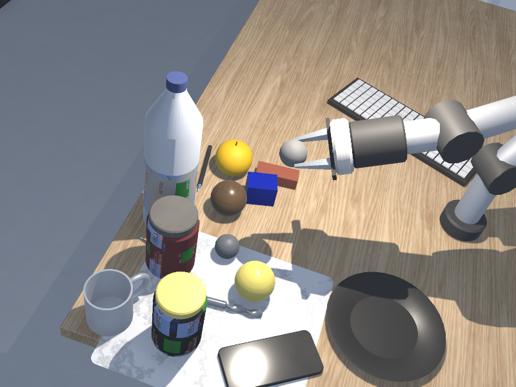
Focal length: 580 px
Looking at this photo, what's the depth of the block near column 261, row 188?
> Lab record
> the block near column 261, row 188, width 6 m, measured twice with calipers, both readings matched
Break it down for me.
6 m can't be right, so I'll go by the picture.
Real size ~ 6.0 cm
Edge pixels: (245, 187), (277, 190)
Size in pixels = sqrt((277 - 245)**2 + (190 - 187)**2) = 32 px
Depth = focal length * real size / size in pixels = 580 * 6.0 / 32 = 108.8 cm
